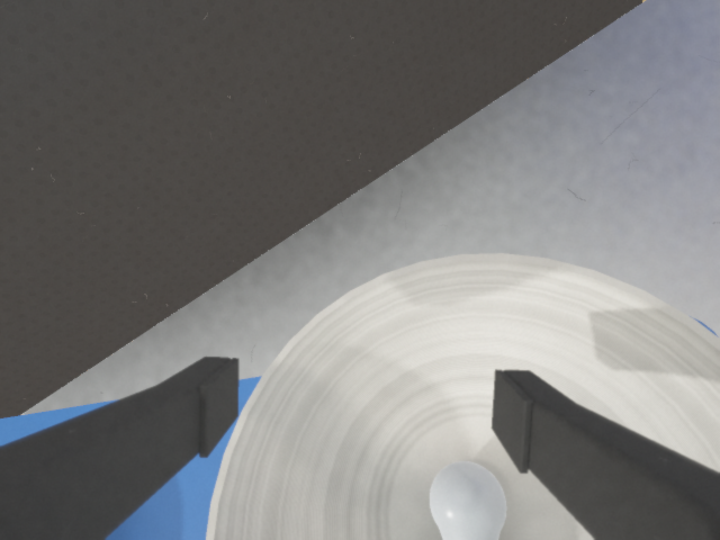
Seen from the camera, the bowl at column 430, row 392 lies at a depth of 7 inches.
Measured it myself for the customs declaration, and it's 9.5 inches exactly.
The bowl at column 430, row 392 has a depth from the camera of 9.5 inches.
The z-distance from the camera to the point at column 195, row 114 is 22.5 inches.
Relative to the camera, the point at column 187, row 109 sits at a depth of 22.2 inches.
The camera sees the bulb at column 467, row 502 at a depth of 7.2 inches.
